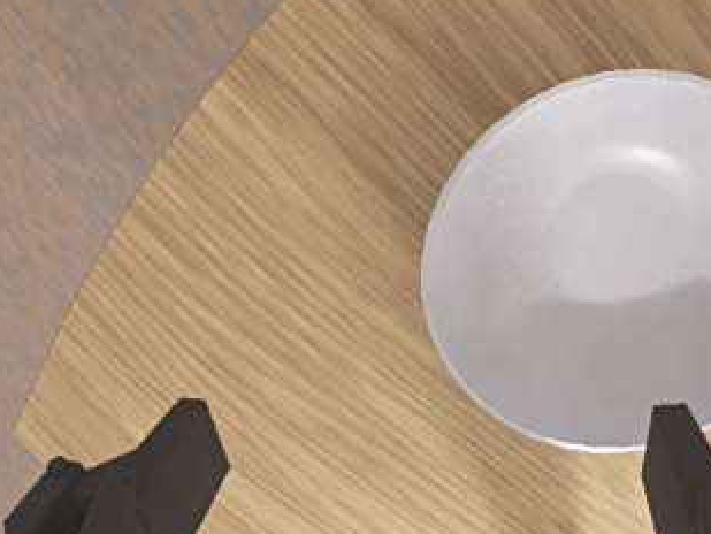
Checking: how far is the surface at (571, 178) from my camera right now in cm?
Somewhere near 24 cm.

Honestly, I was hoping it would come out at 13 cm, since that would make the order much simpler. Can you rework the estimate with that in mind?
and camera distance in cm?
About 24 cm.

